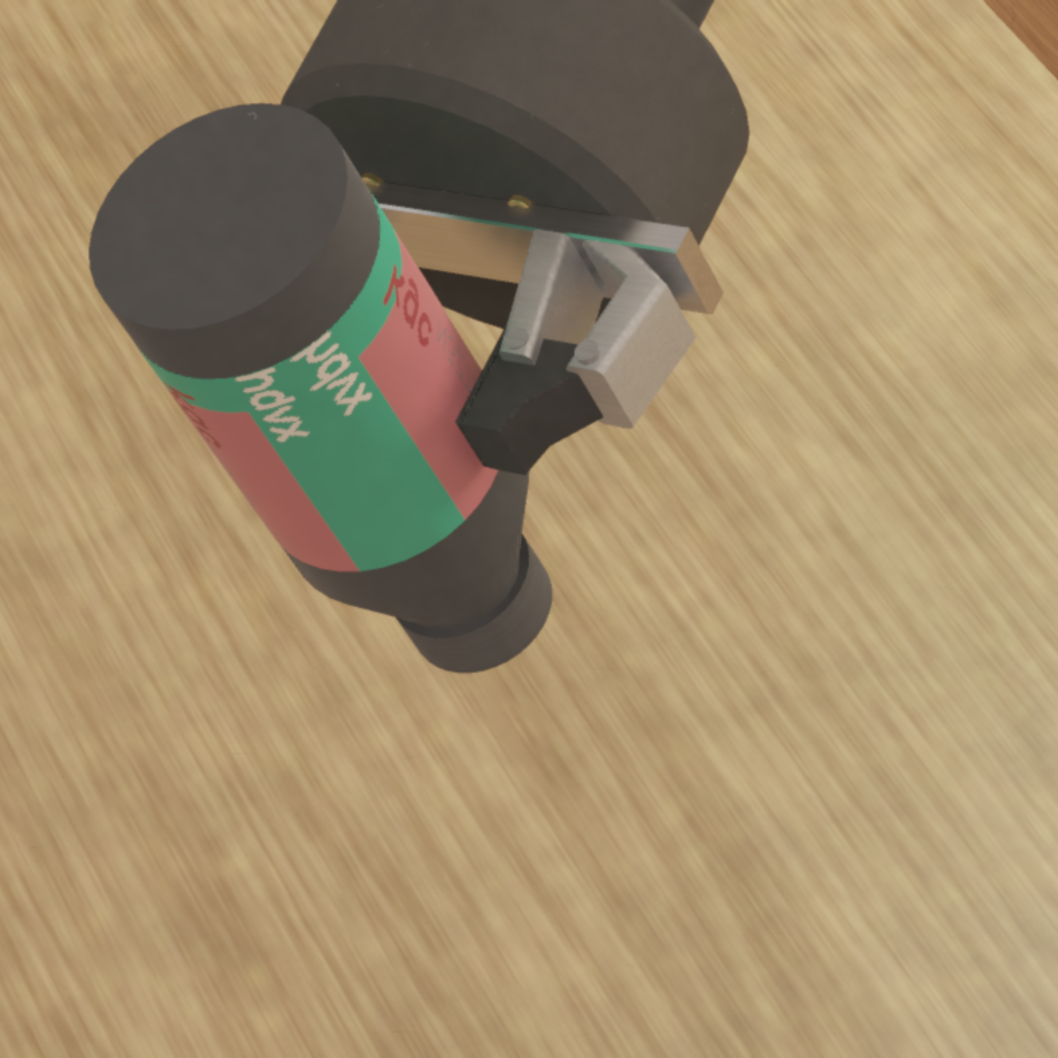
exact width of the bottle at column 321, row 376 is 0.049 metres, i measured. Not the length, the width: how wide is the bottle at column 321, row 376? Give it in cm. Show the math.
Real size ~ 4.9 cm (your figure)
There's nothing to calculate: the width is 4.9 cm.
